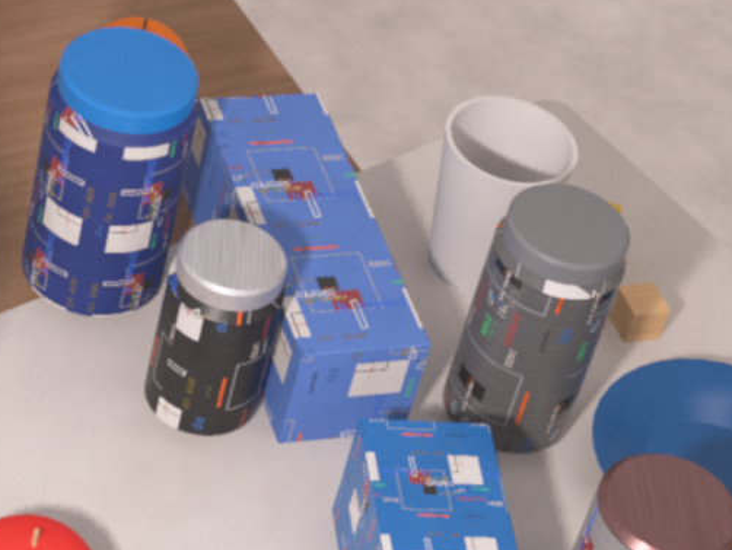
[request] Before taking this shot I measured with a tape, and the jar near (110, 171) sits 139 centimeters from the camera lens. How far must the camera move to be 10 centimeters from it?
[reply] 129 centimeters
